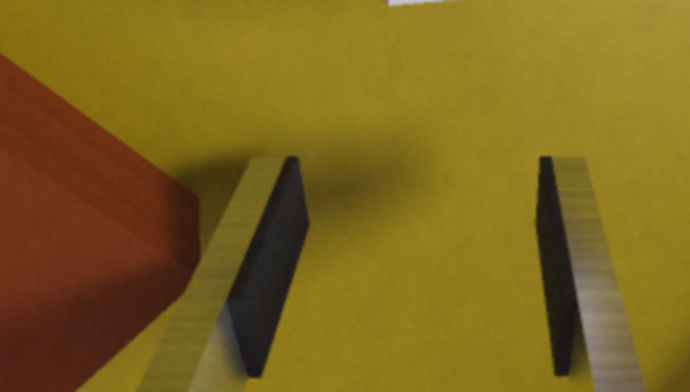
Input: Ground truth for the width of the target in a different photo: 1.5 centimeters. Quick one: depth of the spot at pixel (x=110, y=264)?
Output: I'd estimate 11.1 centimeters.
